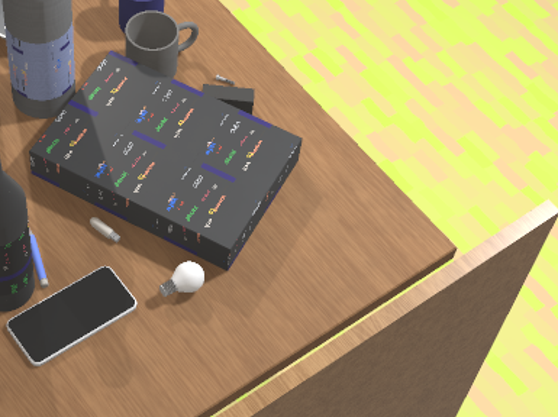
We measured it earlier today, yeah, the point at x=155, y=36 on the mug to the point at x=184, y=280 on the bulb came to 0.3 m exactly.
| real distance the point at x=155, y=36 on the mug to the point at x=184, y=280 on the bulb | 0.3 m. |
